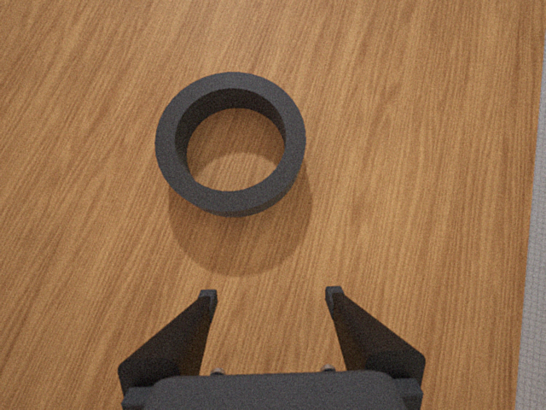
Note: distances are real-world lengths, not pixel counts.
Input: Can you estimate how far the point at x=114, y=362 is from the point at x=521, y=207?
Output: 30.3 cm
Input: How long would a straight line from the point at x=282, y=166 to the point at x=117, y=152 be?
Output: 13.2 cm
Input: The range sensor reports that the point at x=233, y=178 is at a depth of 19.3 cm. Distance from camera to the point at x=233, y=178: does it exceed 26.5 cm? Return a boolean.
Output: False
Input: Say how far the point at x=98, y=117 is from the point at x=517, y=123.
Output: 34.7 cm
